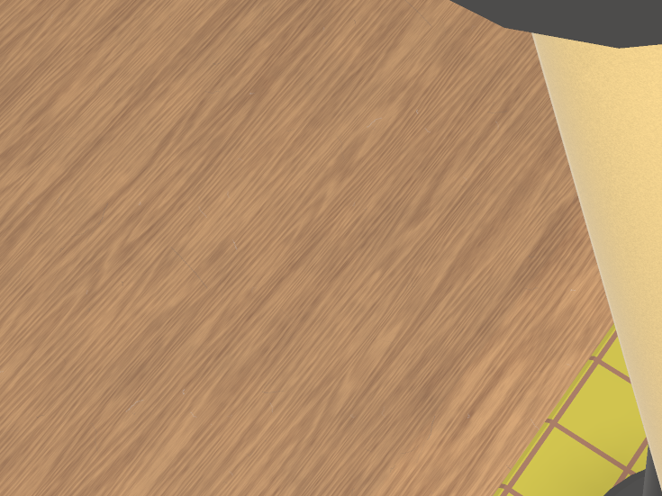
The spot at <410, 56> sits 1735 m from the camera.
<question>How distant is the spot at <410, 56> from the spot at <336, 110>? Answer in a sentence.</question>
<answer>It comes to 102 millimetres.</answer>
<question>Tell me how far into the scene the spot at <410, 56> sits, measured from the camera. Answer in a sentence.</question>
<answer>I think there's been a mix-up: it looks like 1735 millimetres, not 1735 m.</answer>
